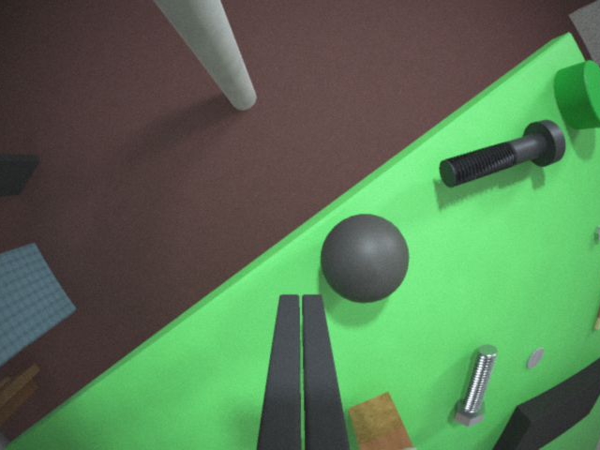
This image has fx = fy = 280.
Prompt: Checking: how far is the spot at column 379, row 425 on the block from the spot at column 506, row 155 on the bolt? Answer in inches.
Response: 7.2 inches.

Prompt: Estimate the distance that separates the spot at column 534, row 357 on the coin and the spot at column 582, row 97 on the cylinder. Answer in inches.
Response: 8.9 inches.

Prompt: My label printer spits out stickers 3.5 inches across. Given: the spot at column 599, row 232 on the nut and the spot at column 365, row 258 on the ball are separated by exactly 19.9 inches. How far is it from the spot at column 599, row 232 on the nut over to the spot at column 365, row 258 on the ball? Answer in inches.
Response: 19.9 inches.

